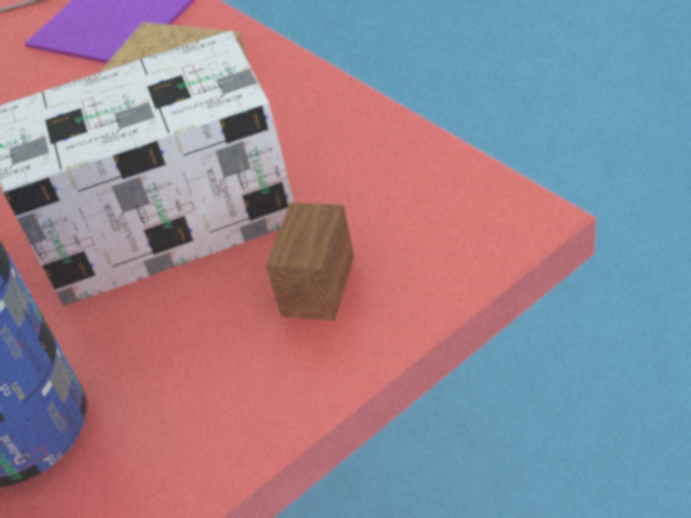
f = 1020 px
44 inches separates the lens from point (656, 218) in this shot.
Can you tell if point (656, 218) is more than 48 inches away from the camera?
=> No.
